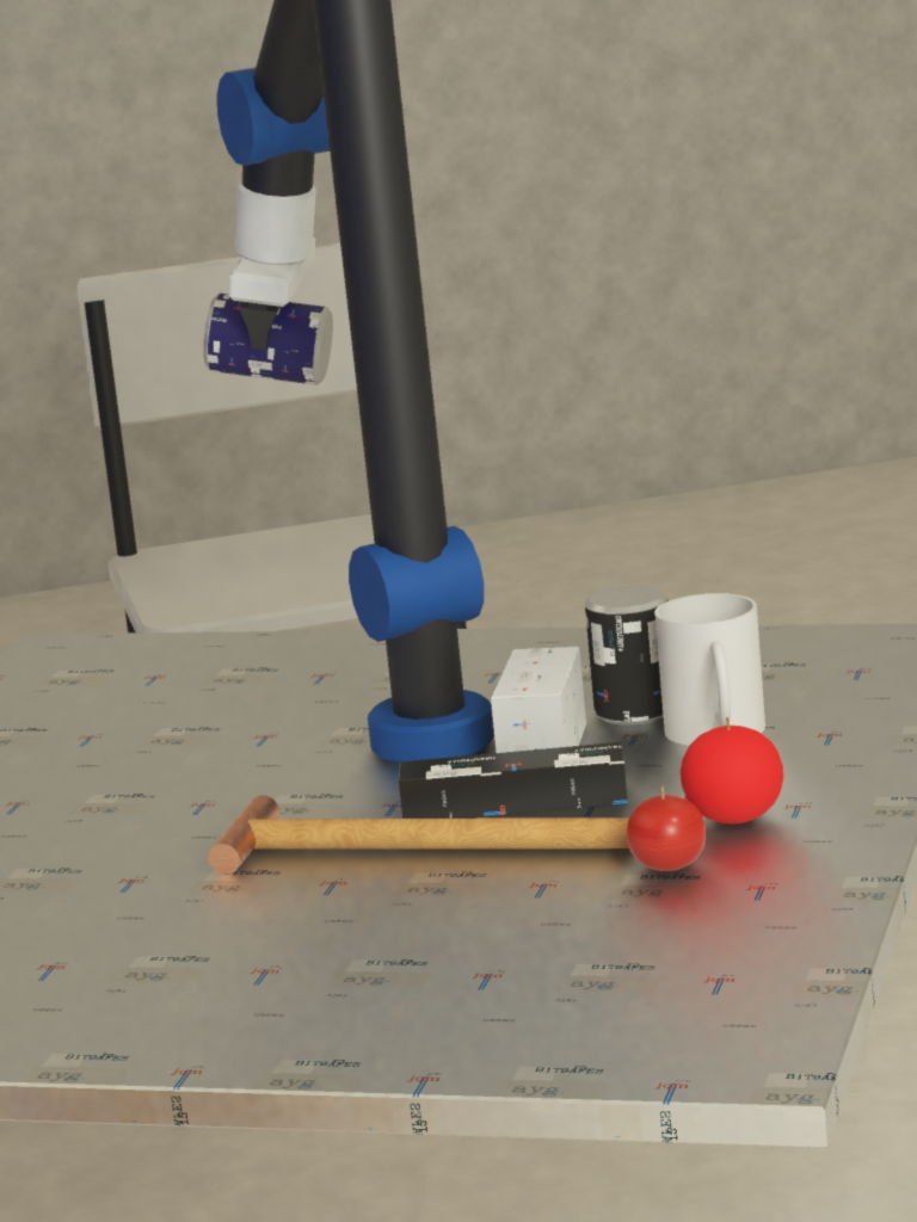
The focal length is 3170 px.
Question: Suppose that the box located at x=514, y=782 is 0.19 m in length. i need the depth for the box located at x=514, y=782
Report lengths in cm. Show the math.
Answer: True span = 19.0 cm (from the question)
Edge pixels: (401, 792), (624, 772)
Span in pixels = √((624 - 401)² + (792 - 772)²) = 224 px
Distance = focal length × true span / span in pixels = 3170 × 19.0 / 224 = 268.9 cm
